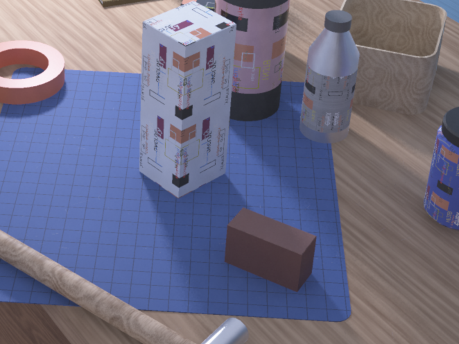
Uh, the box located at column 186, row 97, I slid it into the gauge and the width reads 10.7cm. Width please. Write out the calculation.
Physical span ≈ 10.7 cm (from the question)
There's nothing to calculate: the width is 10.7 cm.
